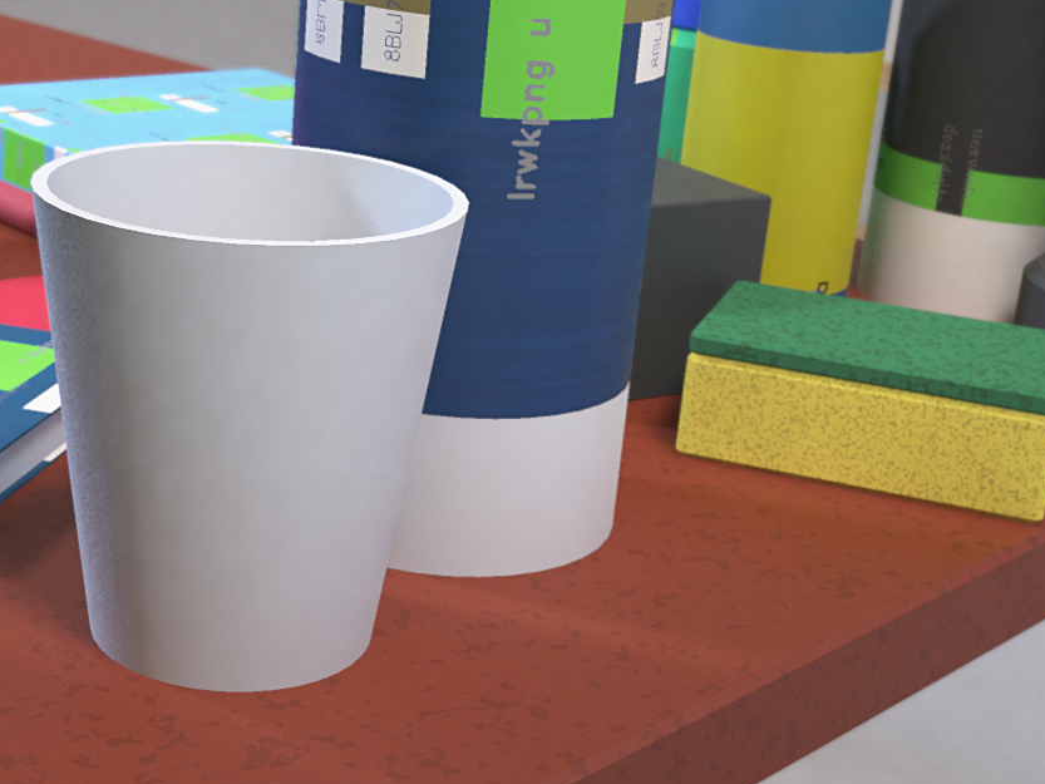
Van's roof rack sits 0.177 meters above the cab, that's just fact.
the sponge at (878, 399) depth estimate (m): 0.512
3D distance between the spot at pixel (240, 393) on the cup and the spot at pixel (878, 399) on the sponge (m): 0.222
